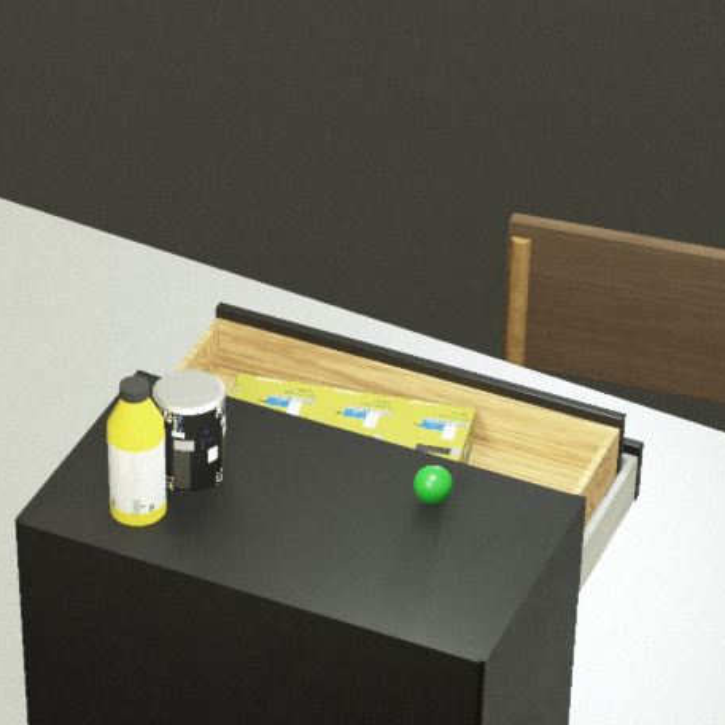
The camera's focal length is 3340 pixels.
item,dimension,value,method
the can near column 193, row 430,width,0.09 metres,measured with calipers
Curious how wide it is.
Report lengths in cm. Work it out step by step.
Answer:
Physical span ≈ 9.0 cm (your figure)
No estimate is needed, so the answer is 9.0 cm.
